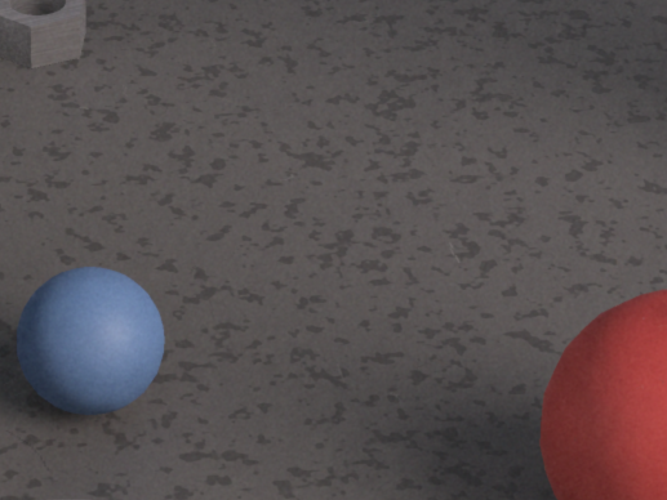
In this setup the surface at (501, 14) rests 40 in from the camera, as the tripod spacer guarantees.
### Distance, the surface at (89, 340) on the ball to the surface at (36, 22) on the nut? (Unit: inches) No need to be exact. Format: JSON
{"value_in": 8}

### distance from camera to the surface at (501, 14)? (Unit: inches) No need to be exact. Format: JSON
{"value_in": 40}

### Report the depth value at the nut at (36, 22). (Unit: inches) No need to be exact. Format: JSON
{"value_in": 38}

